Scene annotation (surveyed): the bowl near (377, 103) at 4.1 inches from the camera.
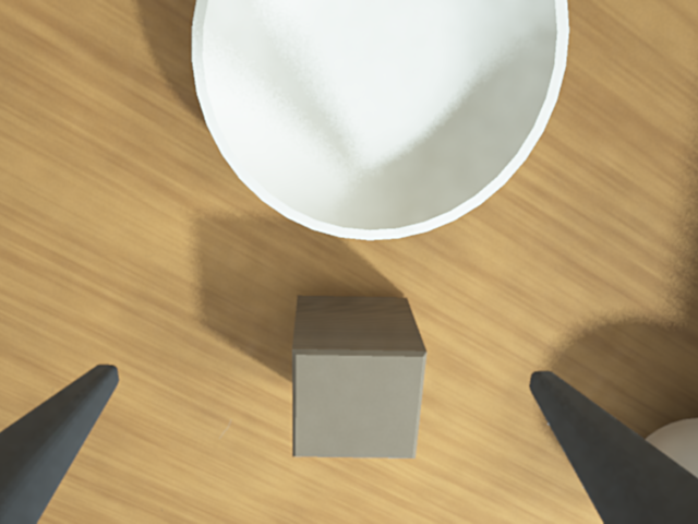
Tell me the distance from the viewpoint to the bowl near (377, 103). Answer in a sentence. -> The bowl near (377, 103) sits 4.1 inches from the camera.
